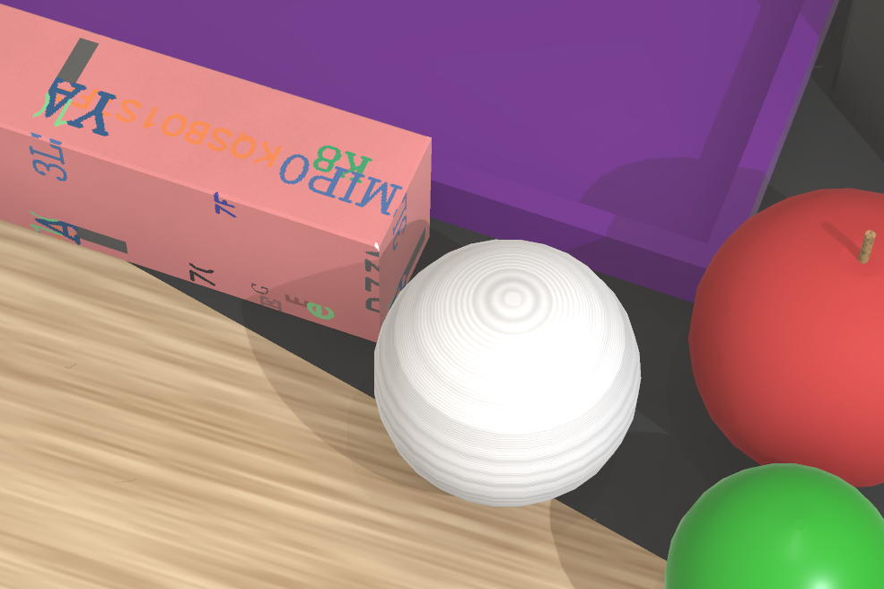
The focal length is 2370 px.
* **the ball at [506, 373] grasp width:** 6 cm.
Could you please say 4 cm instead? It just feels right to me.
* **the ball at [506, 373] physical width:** 6 cm.
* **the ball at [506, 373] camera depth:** 56 cm.
